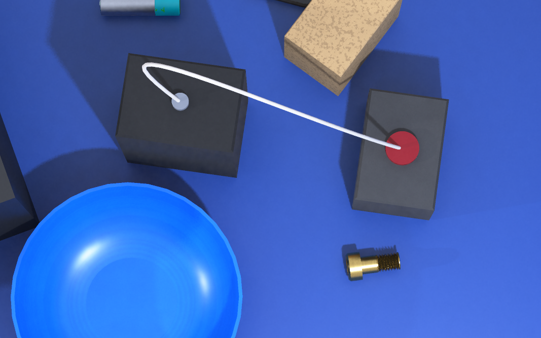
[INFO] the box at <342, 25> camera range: 1.68 m
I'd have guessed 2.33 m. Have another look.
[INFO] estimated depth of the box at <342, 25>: 1.68 m
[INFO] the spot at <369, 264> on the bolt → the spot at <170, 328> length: 0.18 m
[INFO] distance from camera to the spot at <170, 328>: 1.72 m
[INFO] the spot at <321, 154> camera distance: 1.75 m
